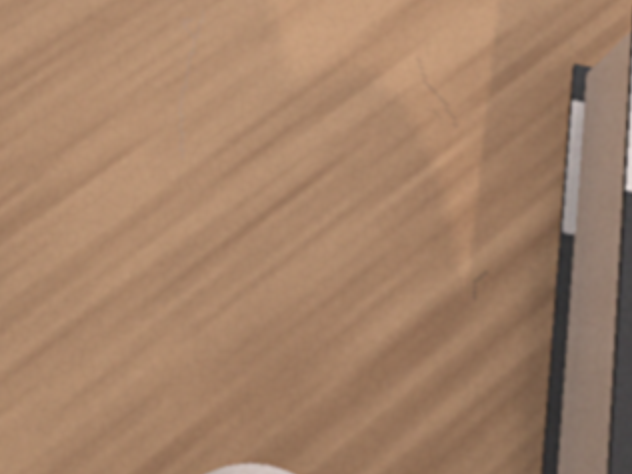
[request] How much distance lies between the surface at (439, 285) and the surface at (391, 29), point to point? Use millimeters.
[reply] The direct distance between the surface at (439, 285) and the surface at (391, 29) works out to 45 millimeters.
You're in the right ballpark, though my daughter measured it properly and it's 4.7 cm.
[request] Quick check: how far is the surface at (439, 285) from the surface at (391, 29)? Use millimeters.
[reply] The vector from the surface at (439, 285) to the surface at (391, 29) has a length of 47 millimeters.
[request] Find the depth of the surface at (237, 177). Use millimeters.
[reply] The z-distance from the camera to the surface at (237, 177) is 154 millimeters.
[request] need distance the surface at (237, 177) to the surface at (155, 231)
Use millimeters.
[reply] From the surface at (237, 177) to the surface at (155, 231) it is 17 millimeters.
